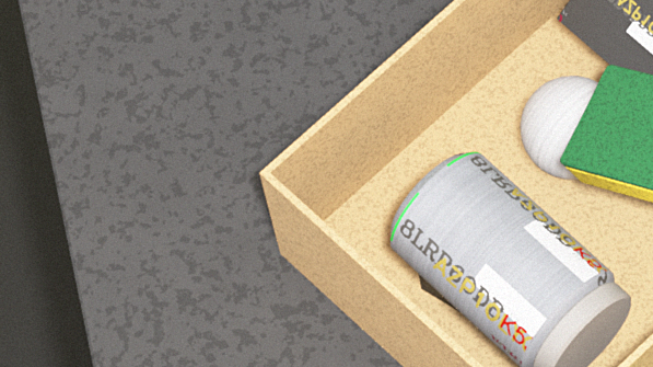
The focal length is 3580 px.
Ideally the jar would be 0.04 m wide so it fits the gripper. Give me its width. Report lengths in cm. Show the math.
Distance ≈ 223.6 cm
Opposite edges: (465, 315), (553, 220)
Apparent size = sqrt((553 - 465)^2 + (315 - 220)^2) = 129 px
Actual size = distance * apparent size / focal length = 223.6 * 129 / 3580 = 8.1 cm
